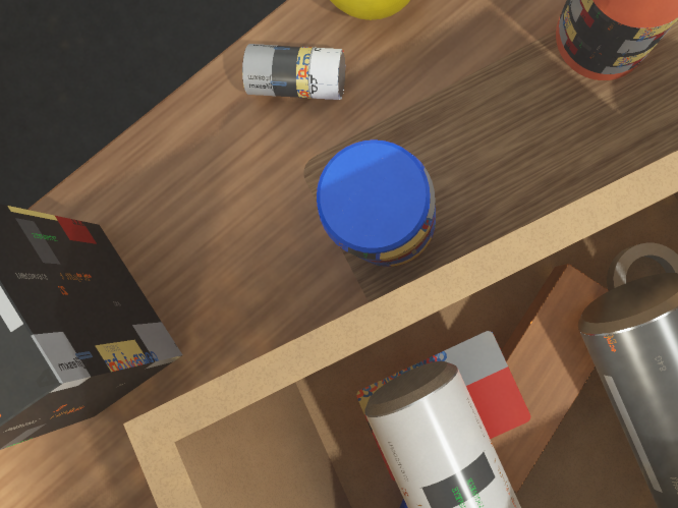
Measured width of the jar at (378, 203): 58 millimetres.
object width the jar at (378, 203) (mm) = 58
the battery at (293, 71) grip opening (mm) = 31
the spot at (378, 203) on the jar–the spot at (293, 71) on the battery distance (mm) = 150
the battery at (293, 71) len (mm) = 65
